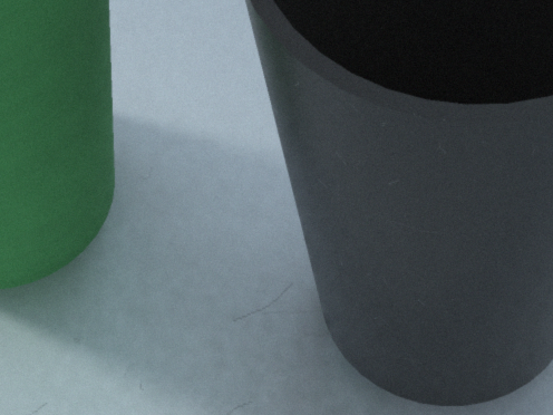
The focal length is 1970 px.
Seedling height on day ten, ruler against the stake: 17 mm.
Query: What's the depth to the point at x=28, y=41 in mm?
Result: Its depth is about 311 mm.
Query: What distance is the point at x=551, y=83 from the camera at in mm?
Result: Estimated at 349 mm.
